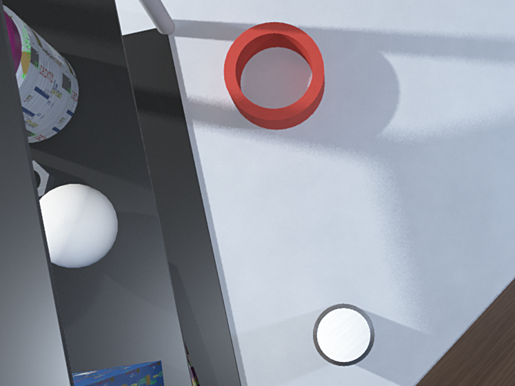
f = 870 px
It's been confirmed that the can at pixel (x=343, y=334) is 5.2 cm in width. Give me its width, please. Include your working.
Actual span ≈ 5.2 cm, as given
So the width is 5.2 cm.
